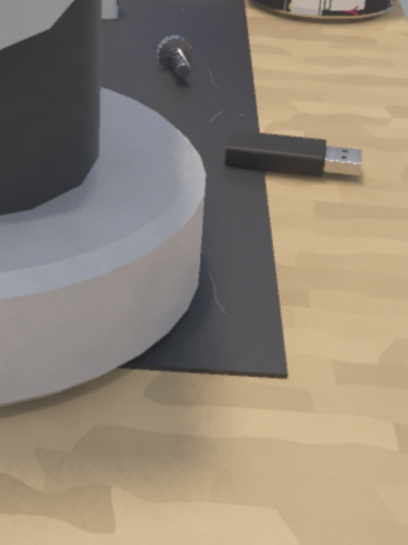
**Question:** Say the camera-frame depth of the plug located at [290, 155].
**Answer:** 35.2 cm

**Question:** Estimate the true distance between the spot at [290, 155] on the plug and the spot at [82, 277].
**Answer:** 13.9 cm

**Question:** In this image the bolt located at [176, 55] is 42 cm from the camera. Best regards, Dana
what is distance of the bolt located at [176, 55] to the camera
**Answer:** 42 cm

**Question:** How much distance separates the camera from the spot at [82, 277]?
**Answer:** 22.7 cm

